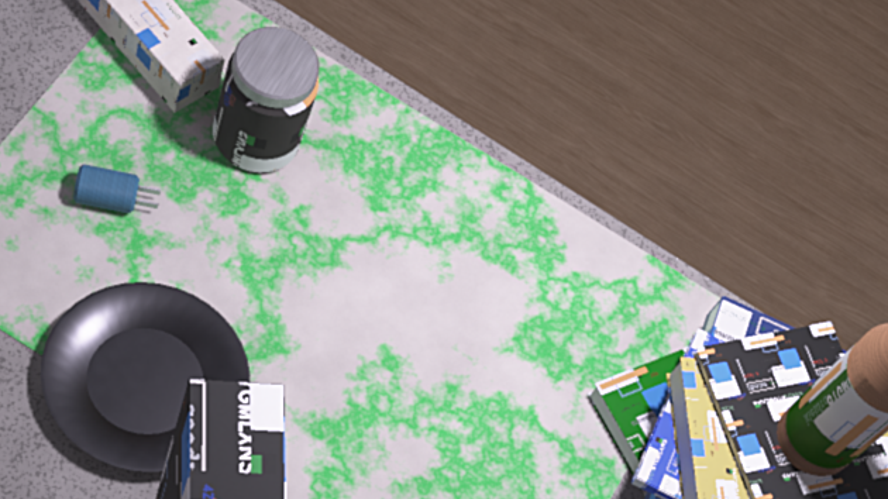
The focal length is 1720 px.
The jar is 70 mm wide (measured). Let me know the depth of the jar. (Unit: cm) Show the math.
Actual size ~ 7.0 cm, as given
Endpoints: (221, 88), (310, 110)
Apparent size = sqrt((310 - 221)**2 + (110 - 88)**2) = 92 px
Depth = focal length * actual size / apparent size = 1720 * 7.0 / 92 = 130.9 cm
